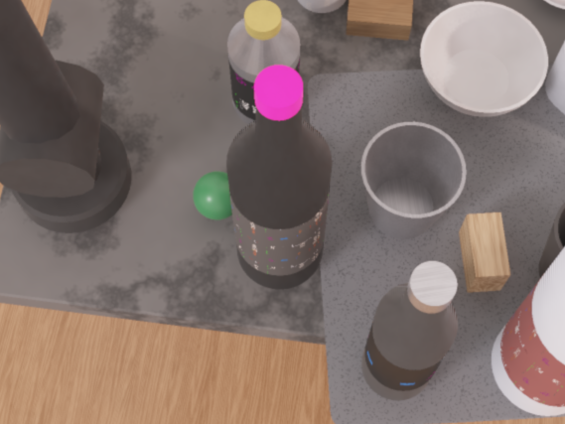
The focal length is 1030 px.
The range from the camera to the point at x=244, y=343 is 1.805 m.
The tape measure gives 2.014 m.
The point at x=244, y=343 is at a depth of 2.014 m.
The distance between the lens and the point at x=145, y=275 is 1.006 m.
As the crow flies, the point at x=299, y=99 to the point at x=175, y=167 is 0.367 m.
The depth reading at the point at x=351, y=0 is 1.086 m.
